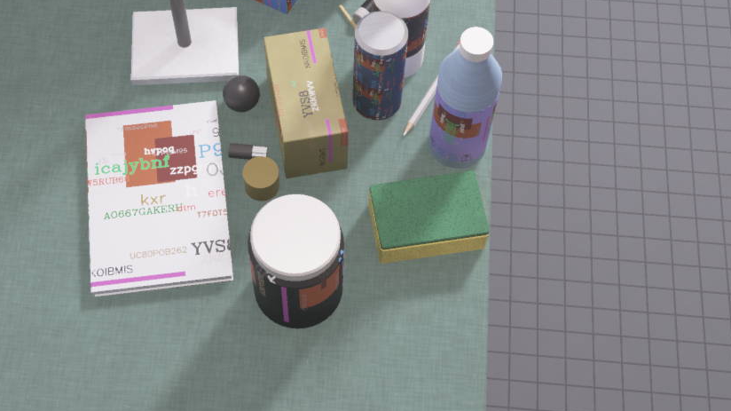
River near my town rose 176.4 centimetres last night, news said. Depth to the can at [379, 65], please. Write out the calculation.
Actual size ≈ 5.1 cm
Edge pixels: (354, 65), (405, 66)
Apparent size = sqrt((405 - 354)^2 + (66 - 65)^2) = 51 px
Focal length ≈ 1190 px
Depth = focal length * actual size / apparent size = 1190 * 5.1 / 51 = 119.0 cm
